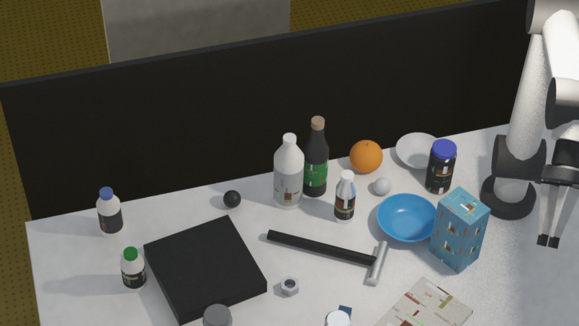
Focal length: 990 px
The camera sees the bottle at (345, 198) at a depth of 2.3 m.
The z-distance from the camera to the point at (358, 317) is 2.2 m.
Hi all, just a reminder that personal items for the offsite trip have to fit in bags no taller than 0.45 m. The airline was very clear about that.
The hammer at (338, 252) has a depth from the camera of 2.2 m.
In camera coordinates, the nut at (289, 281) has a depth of 2.2 m.
